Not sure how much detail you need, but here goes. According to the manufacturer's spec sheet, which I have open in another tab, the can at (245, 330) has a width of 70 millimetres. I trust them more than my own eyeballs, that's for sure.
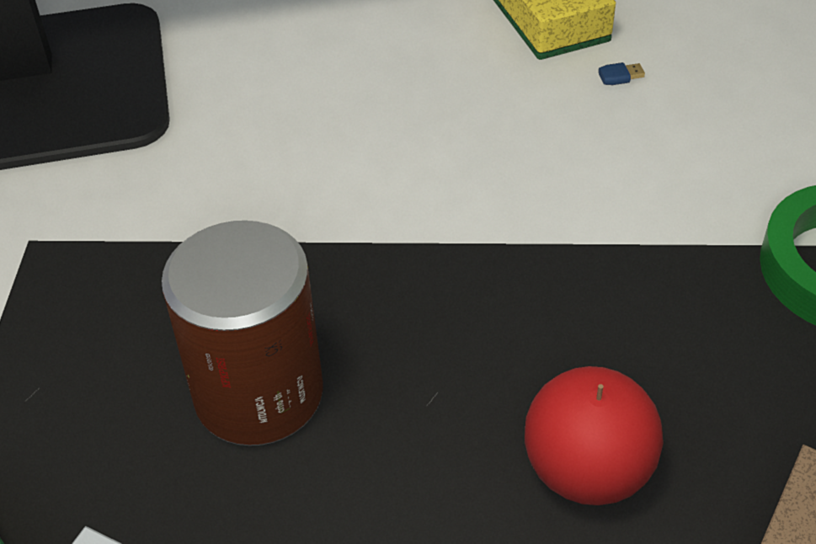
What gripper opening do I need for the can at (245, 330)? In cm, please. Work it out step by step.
Real size = 7.0 cm (given)
No estimate is needed, so the answer is 7.0 cm.
